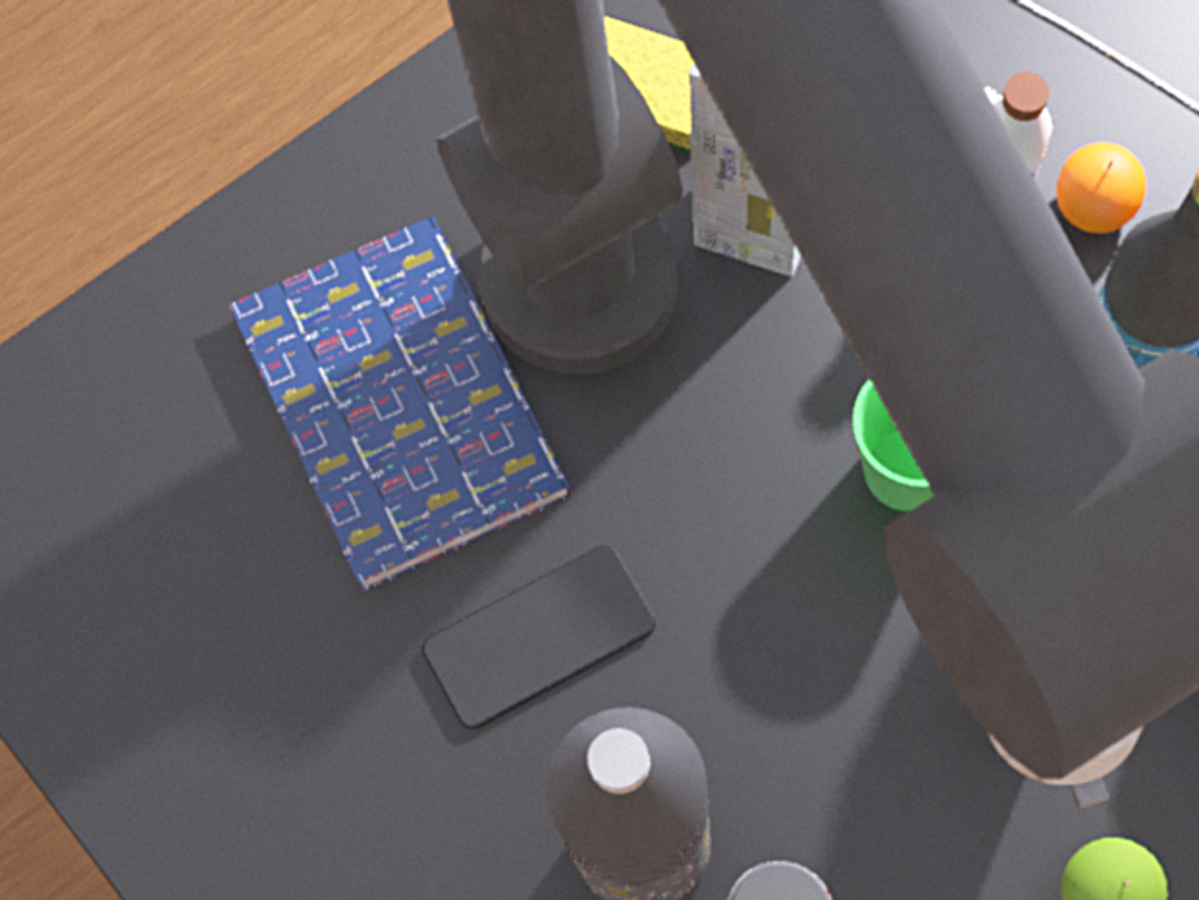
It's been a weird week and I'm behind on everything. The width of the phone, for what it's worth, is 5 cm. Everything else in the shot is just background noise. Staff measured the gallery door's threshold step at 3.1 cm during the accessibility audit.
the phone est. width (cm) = 5
